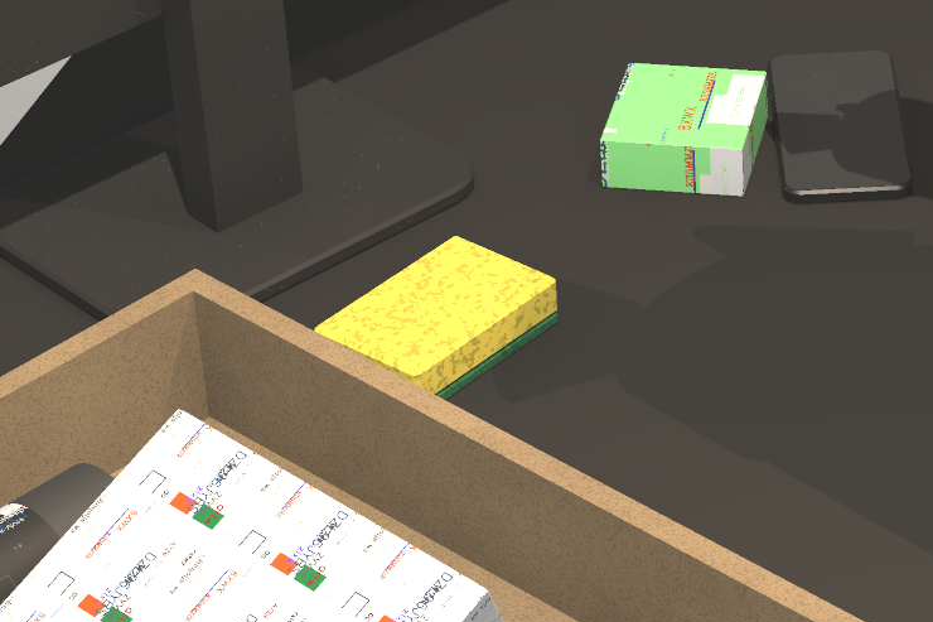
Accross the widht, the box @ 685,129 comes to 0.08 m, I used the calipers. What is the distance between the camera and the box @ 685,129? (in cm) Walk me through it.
True size ≈ 8.0 cm, as given
Opposite edges: (606, 124), (761, 134)
Size in the image = √((761 − 606)² + (134 − 124)²) = 155 px
Focal length ≈ 4100 px
Depth = focal length × true size ÷ size in the image = 4100 × 8.0 ÷ 155 = 211.6 cm
